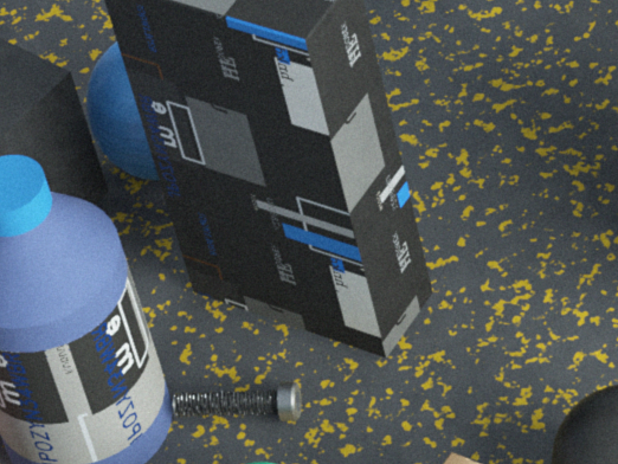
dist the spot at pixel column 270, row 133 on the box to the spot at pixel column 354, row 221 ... 0.05 m
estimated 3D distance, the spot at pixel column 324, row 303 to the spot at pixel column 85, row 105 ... 0.15 m
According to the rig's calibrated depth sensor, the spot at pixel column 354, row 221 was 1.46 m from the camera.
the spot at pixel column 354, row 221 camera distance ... 1.46 m
